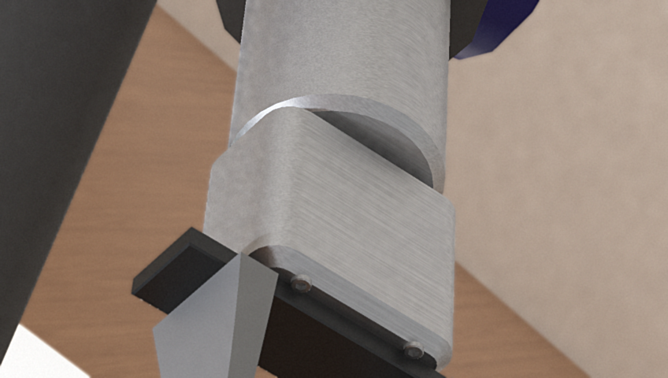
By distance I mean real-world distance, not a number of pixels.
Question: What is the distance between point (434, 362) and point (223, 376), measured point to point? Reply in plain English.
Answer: The distance is about 67 mm.

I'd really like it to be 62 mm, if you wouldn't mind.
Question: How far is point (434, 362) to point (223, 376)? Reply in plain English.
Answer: I'd say 67 mm.

